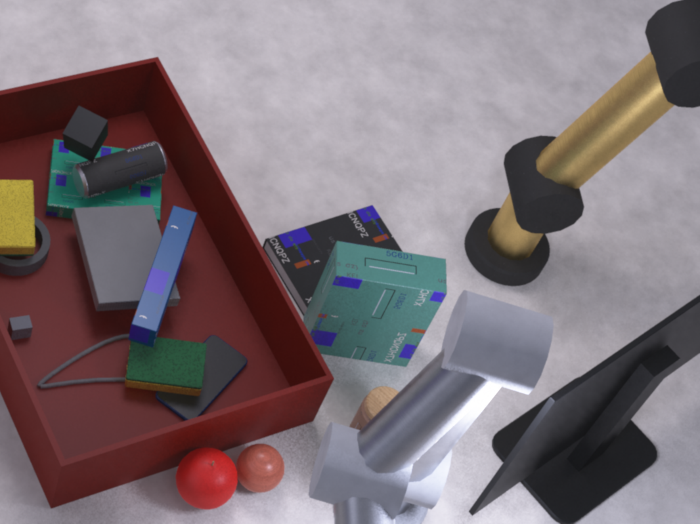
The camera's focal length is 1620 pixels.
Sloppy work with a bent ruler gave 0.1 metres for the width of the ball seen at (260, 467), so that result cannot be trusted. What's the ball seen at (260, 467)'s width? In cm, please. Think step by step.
Distance from the camera ≈ 218.0 cm
Edge pixels: (236, 467), (284, 467)
Span in pixels = 284 - 236 = 48 px
Physical span = distance from the camera * span in pixels / focal length = 218.0 * 48 / 1620 = 6.5 cm
